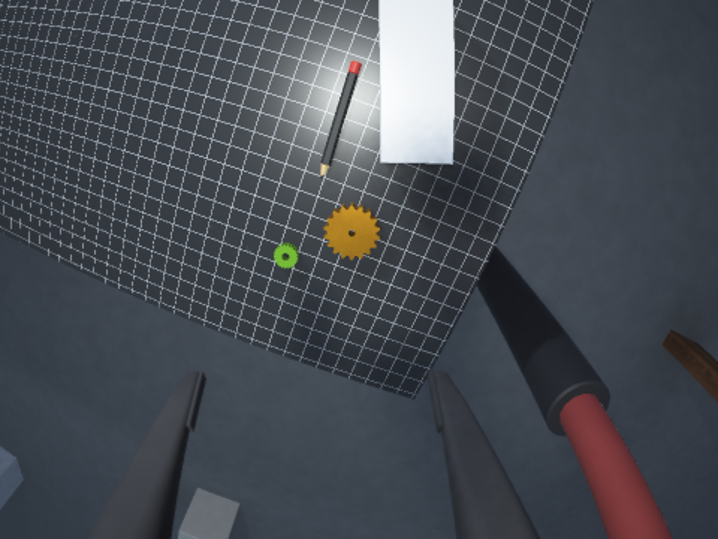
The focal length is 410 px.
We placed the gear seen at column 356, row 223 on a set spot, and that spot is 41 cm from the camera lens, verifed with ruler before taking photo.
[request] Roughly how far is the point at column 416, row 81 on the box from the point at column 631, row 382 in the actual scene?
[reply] I get 161.8 cm.
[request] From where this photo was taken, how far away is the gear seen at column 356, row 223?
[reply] 41 cm, as you mentioned.
